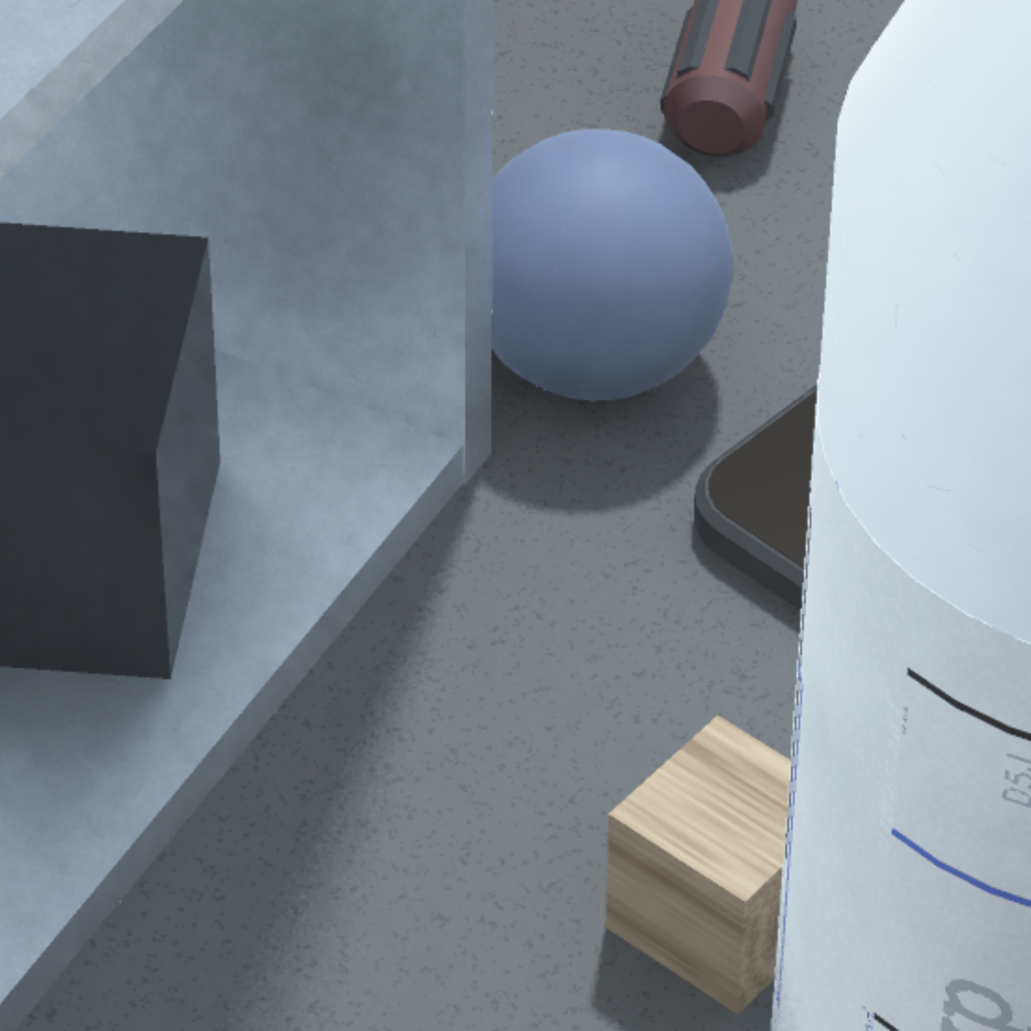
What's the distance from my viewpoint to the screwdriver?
Approx. 71.3 cm

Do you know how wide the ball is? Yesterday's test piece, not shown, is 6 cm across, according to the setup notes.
Approx. 3.8 cm

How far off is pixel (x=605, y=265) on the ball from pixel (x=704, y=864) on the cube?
Approx. 11 cm

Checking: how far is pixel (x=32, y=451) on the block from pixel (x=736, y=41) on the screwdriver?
Approx. 17.4 cm

